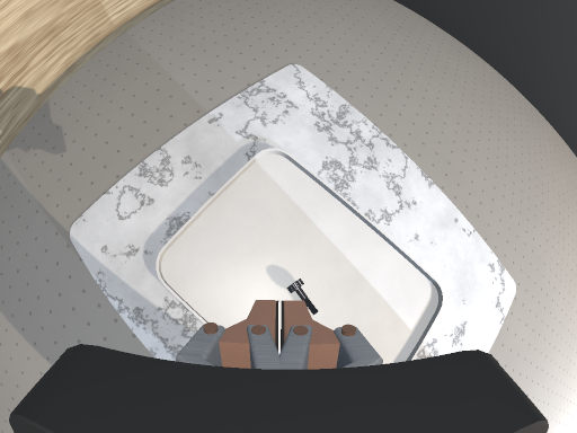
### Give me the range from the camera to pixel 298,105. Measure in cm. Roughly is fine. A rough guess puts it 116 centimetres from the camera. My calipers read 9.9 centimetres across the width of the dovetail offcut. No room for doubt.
About 31 centimetres from the camera.

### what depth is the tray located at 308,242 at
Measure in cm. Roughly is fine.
Depth: 25 centimetres.

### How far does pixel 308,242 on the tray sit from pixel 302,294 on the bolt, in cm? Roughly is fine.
roughly 5 centimetres

